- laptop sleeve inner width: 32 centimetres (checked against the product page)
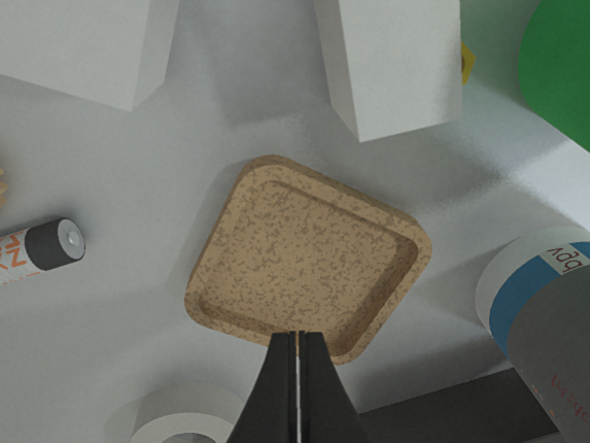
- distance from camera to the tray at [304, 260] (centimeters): 19.3
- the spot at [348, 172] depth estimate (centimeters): 17.9
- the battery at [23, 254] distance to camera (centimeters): 16.3
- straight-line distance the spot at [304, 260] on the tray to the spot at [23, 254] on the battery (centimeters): 11.1
